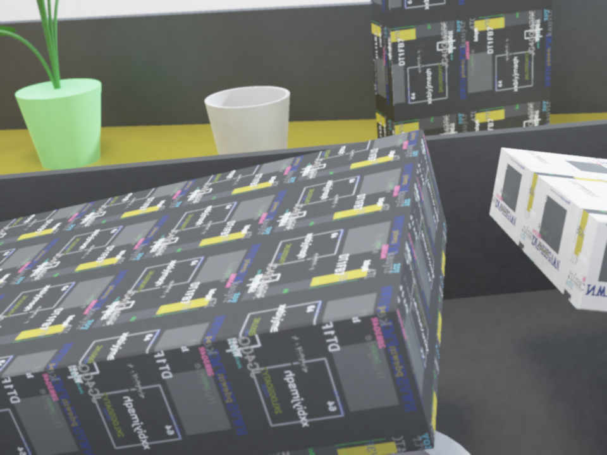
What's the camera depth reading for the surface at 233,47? That's 110.9 cm.
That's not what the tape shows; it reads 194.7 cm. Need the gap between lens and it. The depth is 194.7 cm.
